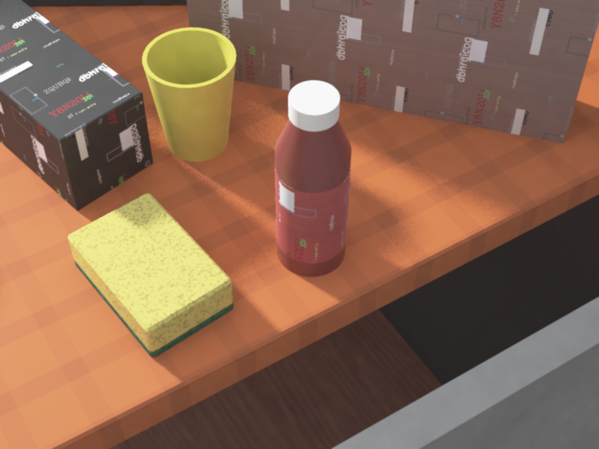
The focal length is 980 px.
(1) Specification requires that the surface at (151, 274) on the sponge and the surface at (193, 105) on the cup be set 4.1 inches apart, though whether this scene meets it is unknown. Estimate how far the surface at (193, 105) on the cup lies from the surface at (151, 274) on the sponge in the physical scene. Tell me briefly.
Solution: I get 5.1 inches.
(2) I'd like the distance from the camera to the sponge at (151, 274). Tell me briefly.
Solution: 24.5 inches or so.
